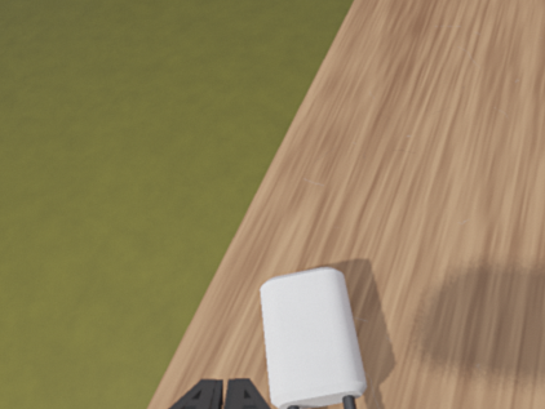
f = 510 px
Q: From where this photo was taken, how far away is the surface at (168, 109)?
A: 57.5 inches.
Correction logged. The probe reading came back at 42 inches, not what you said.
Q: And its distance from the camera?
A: 42 inches.
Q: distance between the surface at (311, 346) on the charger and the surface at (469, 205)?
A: 2.7 inches.
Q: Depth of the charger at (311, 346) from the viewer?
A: 5 inches.
